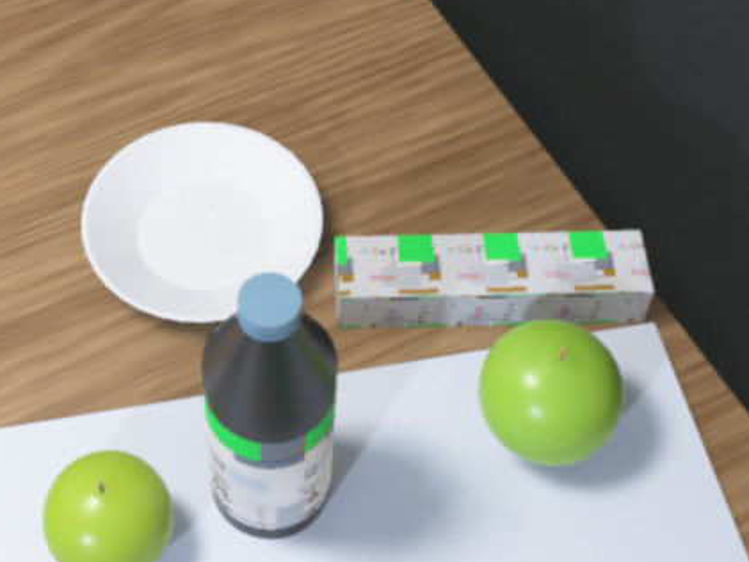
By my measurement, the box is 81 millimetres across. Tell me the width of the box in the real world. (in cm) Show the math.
Actual size = 8.1 cm (given)
So the width is 8.1 cm.
